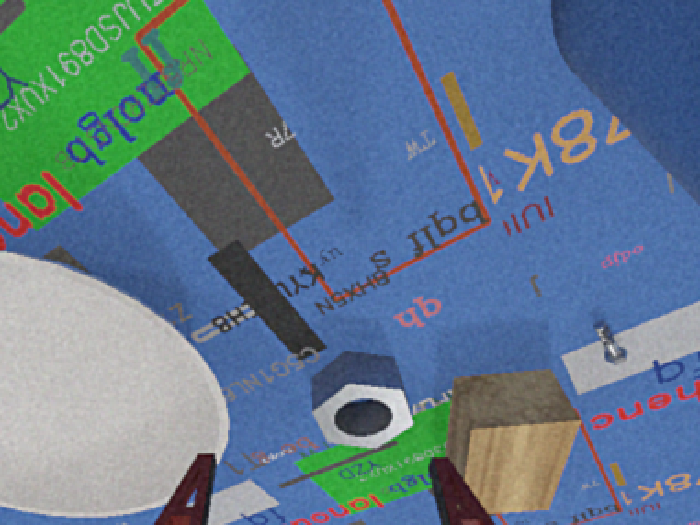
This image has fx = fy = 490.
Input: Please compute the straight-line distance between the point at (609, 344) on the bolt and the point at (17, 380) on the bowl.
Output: 211mm
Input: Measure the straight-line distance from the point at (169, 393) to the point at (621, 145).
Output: 162mm
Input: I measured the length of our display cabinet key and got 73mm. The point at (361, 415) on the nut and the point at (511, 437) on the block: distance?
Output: 53mm
